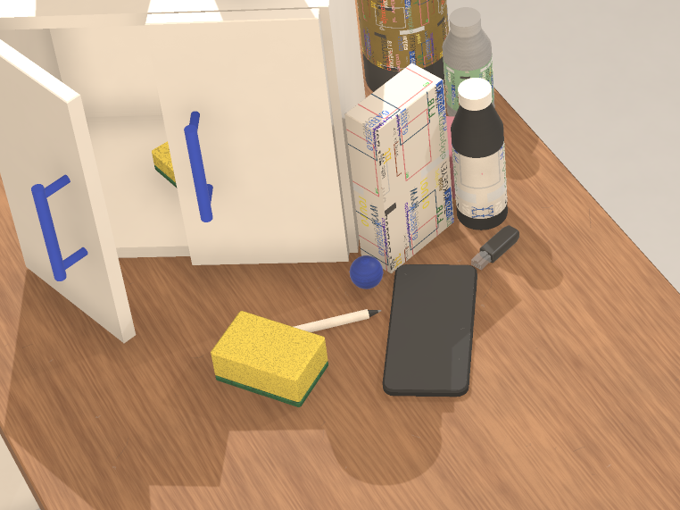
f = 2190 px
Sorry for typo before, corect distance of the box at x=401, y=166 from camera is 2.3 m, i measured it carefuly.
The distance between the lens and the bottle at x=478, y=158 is 2.3 m.
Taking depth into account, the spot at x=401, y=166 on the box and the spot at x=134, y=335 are 0.3 m apart.
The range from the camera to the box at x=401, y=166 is 2.3 m.
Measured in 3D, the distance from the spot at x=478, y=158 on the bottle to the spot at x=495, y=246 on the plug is 0.1 m.
